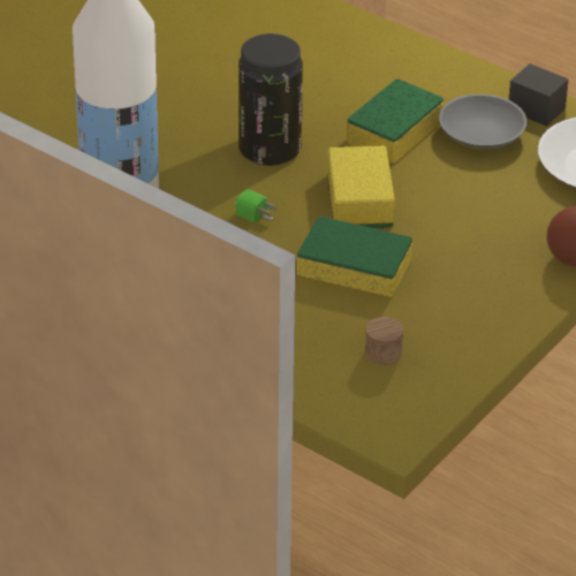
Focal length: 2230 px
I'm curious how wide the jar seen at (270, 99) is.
About 0.07 m

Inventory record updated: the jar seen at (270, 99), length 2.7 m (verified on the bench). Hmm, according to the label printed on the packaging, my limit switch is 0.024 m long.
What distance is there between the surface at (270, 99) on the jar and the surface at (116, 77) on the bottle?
About 0.21 m

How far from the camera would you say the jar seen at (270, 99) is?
About 2.56 m

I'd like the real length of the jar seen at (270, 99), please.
2.7 m can't be right. It looks like about 0.16 m.

